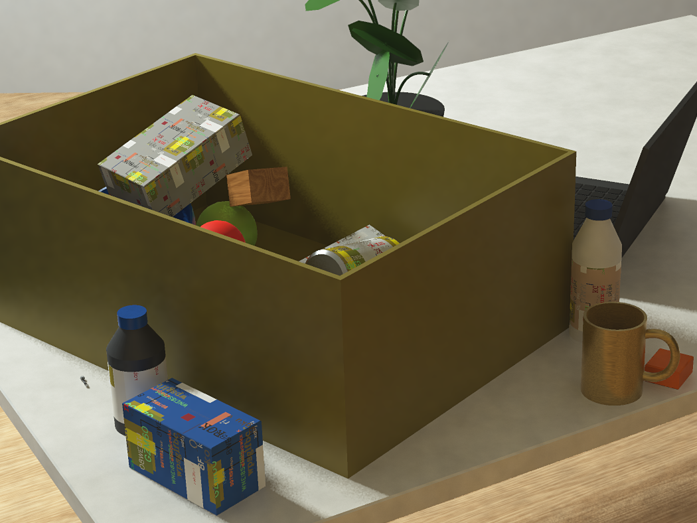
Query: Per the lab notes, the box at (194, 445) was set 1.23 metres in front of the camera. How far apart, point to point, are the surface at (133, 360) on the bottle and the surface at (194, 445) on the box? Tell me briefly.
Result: Straight line: 0.13 metres.
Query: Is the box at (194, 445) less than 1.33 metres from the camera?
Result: yes
